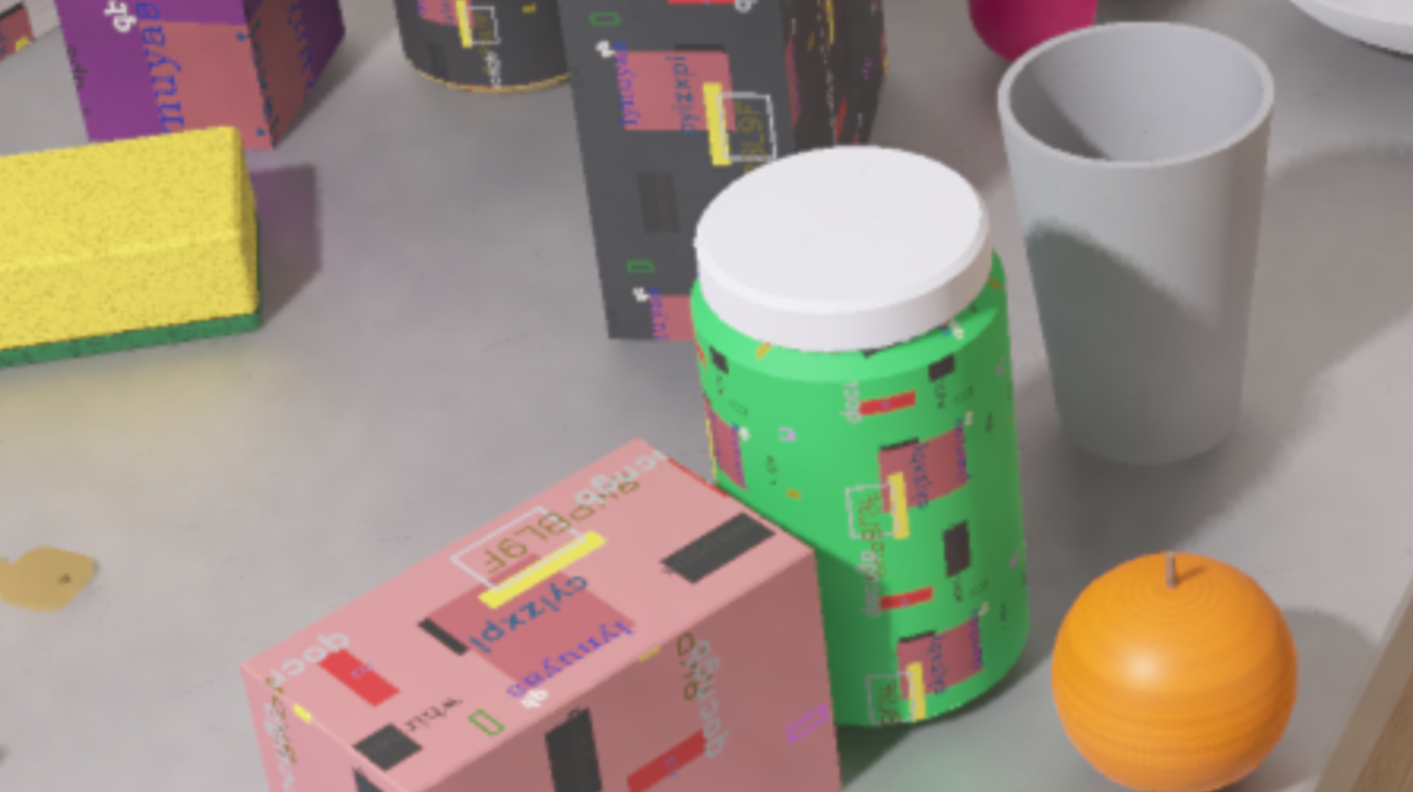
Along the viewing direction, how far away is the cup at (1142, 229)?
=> 96.7 cm
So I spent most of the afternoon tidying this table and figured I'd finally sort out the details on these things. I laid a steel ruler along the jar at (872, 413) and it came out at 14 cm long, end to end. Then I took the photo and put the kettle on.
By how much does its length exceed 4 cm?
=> 10 cm
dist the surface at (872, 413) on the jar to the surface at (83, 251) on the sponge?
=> 30.1 cm
